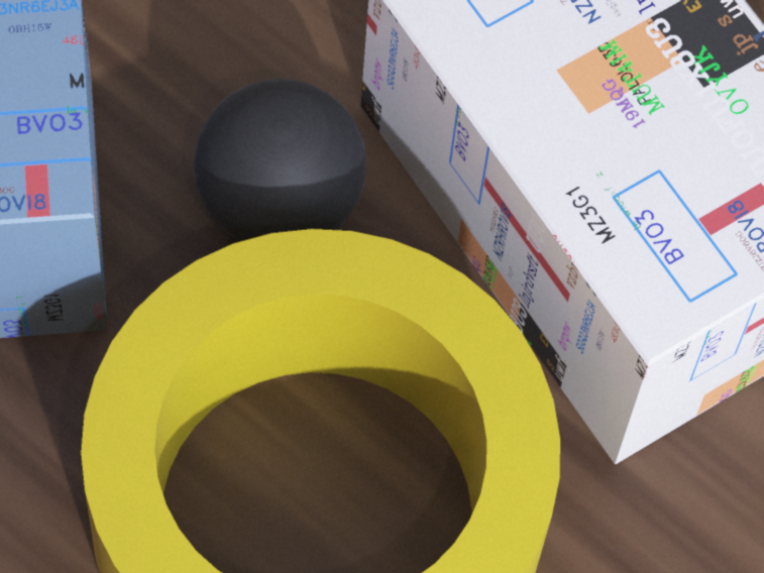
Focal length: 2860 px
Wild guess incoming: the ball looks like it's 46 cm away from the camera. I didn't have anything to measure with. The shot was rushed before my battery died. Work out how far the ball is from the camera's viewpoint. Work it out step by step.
Real size: about 4.2 cm
Opposite edges: (195, 168), (363, 146)
Size in the image = sqrt((363 - 195)^2 + (168 - 146)^2) = 169 px
Distance = focal length * real size / size in the image = 2860 * 4.2 / 169 = 71.1 cm
